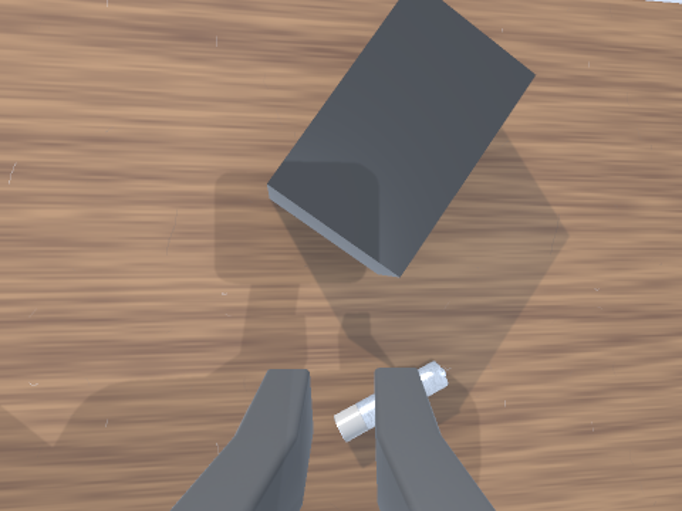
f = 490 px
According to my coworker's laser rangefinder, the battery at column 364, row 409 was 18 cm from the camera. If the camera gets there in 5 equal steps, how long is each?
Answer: That would be 3.6 cm.
